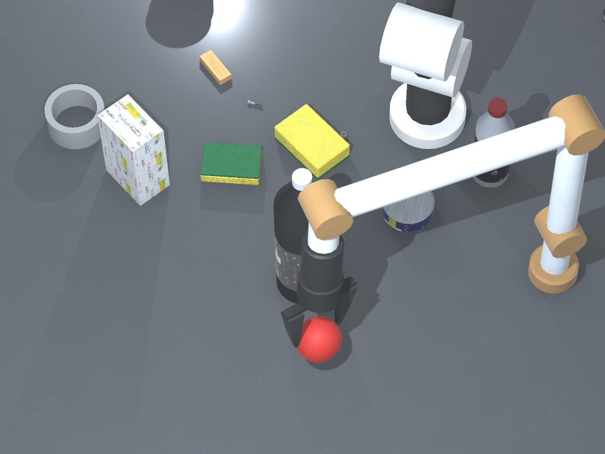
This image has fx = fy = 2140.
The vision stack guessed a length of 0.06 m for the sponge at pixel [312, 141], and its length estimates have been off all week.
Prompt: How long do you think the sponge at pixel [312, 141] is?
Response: About 0.12 m.

